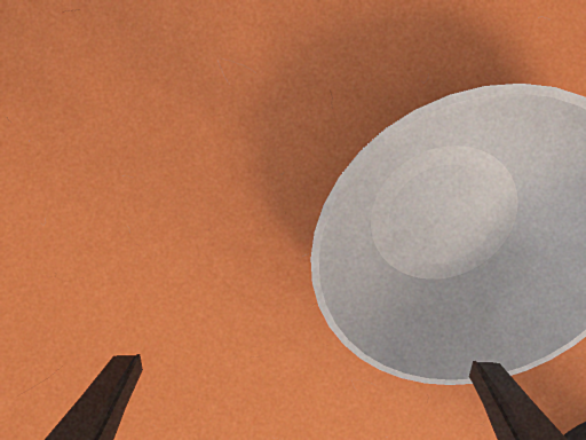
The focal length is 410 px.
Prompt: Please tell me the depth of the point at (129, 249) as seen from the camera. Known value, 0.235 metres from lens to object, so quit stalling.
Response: 0.235 metres

